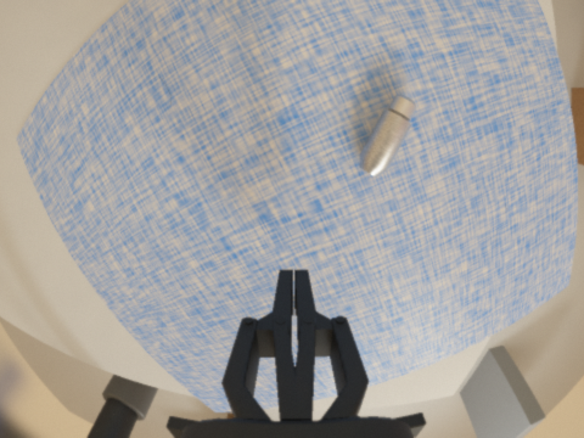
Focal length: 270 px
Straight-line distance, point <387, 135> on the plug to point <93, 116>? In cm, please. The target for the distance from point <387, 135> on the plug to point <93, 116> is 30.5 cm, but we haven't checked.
22.5 cm
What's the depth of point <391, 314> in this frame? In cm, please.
21.7 cm
